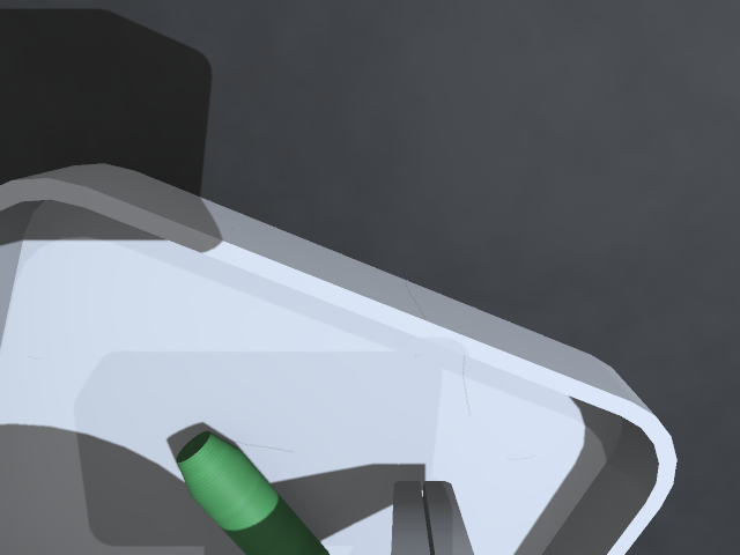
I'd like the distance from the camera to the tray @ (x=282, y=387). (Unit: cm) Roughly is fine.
10 centimetres
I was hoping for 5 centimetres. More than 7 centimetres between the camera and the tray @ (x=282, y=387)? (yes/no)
yes
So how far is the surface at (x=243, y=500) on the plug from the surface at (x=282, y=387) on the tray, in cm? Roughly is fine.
2 centimetres
